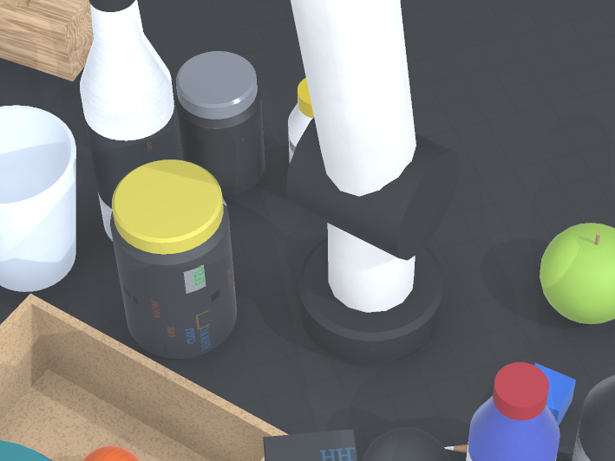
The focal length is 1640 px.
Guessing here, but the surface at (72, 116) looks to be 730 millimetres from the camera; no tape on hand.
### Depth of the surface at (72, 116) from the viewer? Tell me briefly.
Looks like 1252 millimetres.

